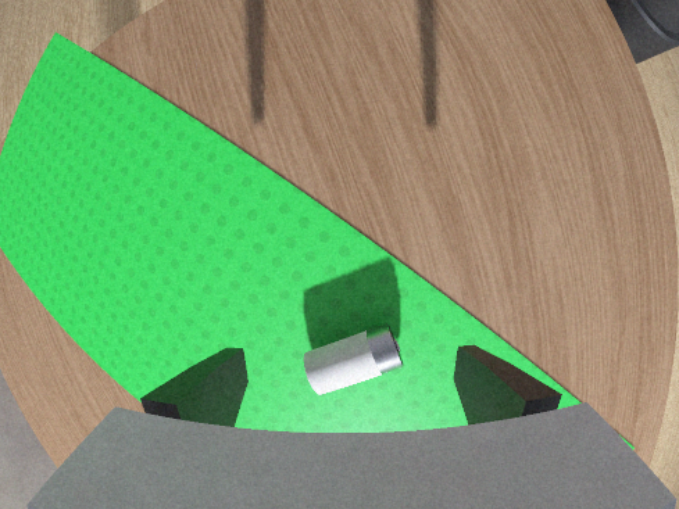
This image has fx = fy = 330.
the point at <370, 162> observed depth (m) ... 0.172
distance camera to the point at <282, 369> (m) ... 0.192
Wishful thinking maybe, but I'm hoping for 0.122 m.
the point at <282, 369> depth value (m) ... 0.192
